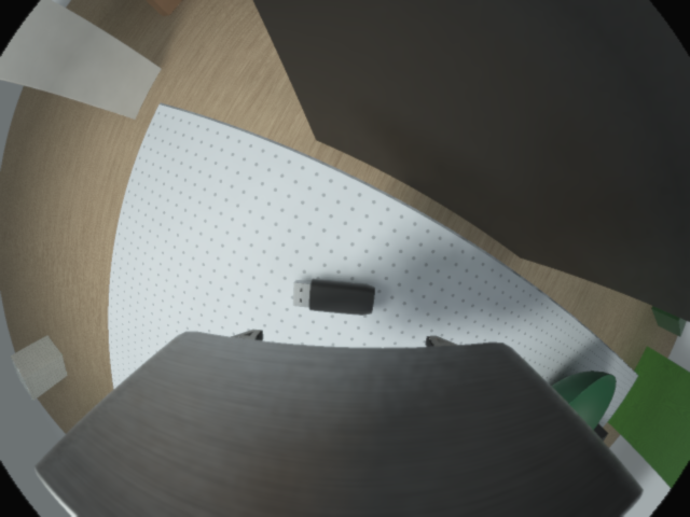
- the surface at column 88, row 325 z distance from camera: 34.1 inches
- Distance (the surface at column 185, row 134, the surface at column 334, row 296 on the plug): 6.2 inches
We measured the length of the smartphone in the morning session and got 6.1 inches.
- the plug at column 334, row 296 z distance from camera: 5.8 inches
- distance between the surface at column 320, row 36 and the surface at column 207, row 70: 32.8 inches
